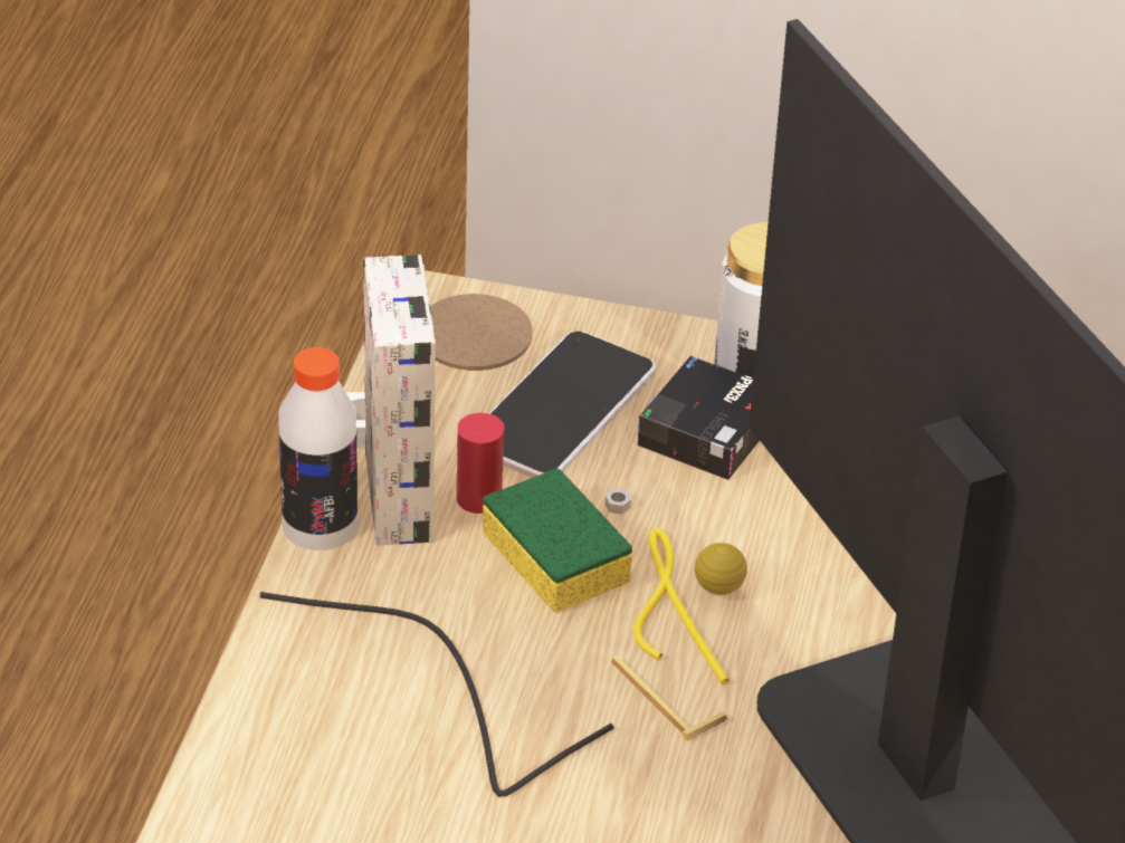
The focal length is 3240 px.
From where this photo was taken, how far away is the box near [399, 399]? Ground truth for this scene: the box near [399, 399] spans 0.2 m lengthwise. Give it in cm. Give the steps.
Real size = 20.0 cm (your figure)
Edges: (398, 256), (401, 543)
Size in the image = √((401 - 398)² + (543 - 256)²) = 287 px
Distance from the camera = focal length · real size / size in the image = 3240 · 20.0 / 287 = 225.8 cm
